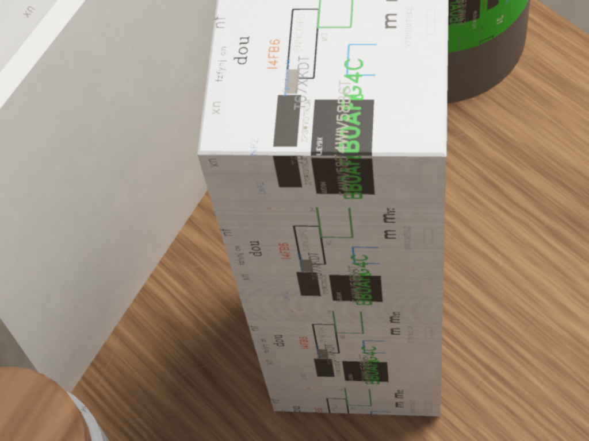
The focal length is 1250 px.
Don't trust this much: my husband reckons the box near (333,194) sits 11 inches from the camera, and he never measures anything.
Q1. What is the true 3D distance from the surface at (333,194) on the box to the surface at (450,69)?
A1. 8.8 inches

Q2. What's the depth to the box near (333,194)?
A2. 14.4 inches

